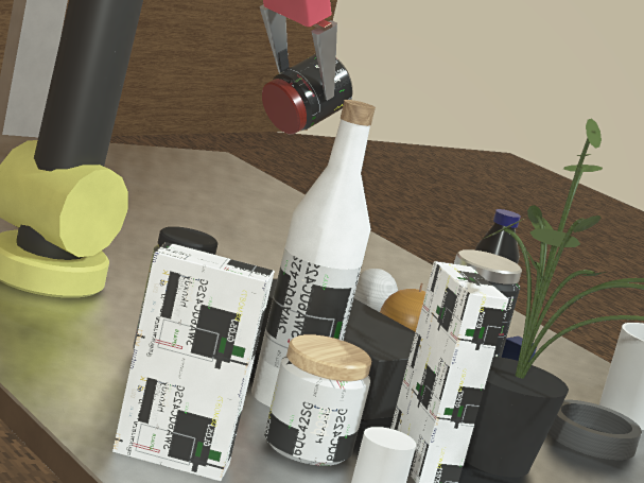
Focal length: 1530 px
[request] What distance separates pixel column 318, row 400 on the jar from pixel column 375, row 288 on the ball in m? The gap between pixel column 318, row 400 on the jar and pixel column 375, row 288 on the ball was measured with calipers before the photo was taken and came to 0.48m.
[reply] Straight line: 0.48m.
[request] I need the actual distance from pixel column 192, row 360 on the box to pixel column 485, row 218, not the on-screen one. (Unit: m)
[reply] I get 4.96m.
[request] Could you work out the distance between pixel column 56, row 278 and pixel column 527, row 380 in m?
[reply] It comes to 0.52m.
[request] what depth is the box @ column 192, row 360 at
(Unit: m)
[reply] Depth: 1.25m.
